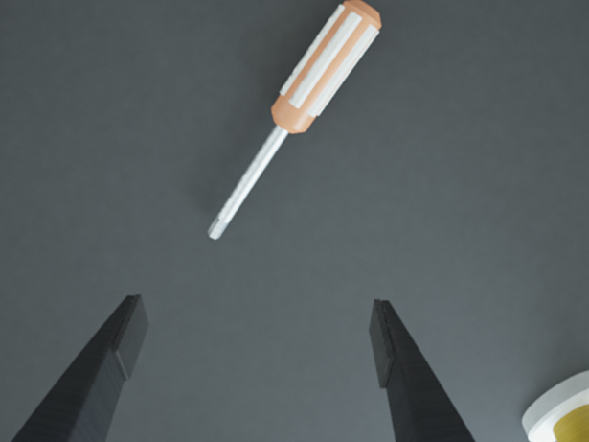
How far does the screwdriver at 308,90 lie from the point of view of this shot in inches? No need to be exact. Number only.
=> 5
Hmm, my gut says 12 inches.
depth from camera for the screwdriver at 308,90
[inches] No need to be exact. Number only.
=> 5
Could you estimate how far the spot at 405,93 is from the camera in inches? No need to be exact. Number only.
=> 6
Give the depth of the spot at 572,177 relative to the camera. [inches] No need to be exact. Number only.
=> 7
